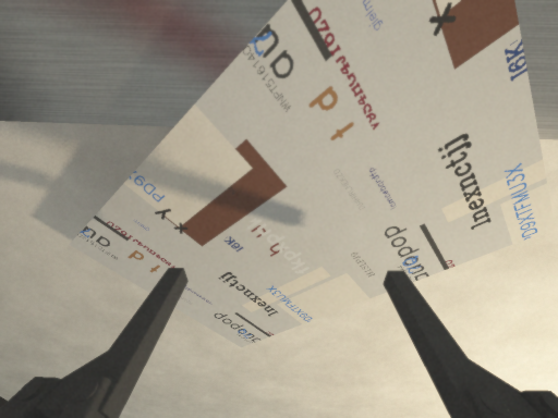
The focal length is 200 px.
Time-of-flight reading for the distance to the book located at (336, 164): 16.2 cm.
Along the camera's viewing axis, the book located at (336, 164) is 16.2 cm out.
